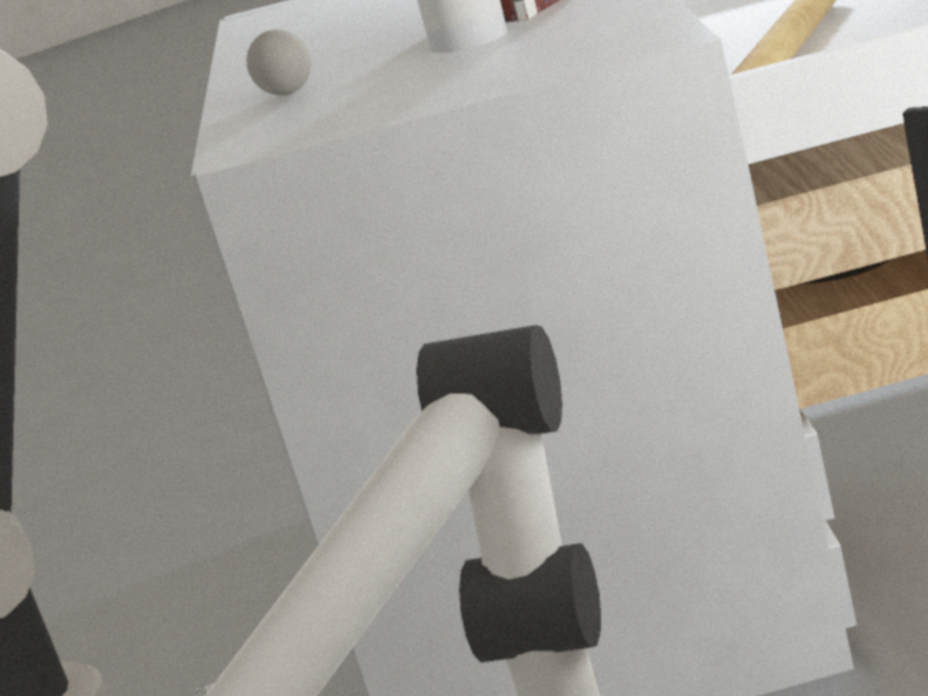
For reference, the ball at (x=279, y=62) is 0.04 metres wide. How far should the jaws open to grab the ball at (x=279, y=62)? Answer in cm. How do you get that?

True span = 4.0 cm, as given
There's nothing to calculate: the width is 4.0 cm.
